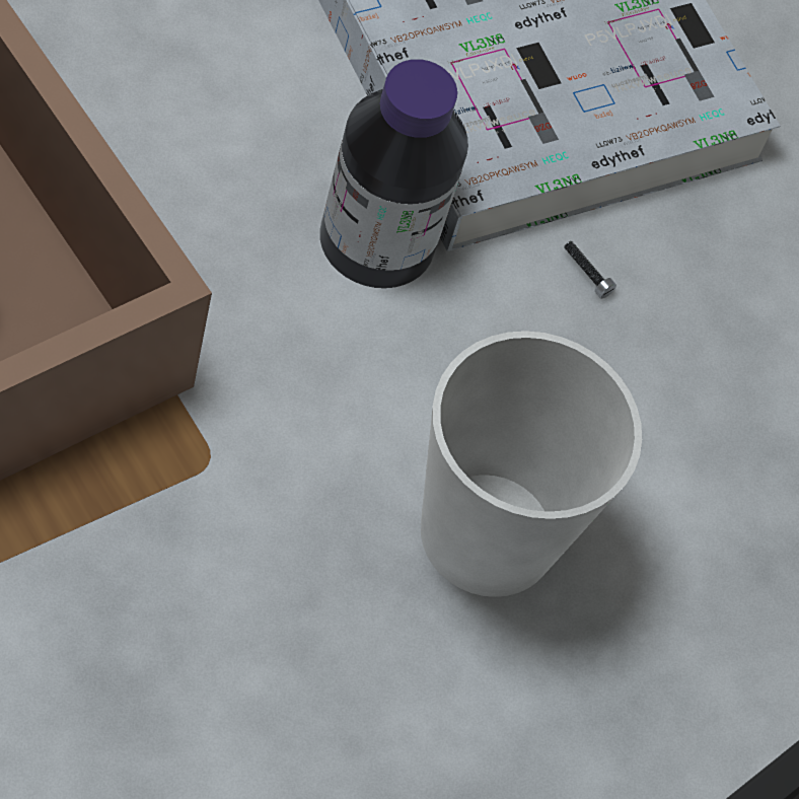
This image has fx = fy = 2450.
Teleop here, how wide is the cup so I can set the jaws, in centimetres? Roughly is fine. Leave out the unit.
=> 11
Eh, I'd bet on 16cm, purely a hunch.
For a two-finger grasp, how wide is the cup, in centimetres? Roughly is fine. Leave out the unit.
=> 11
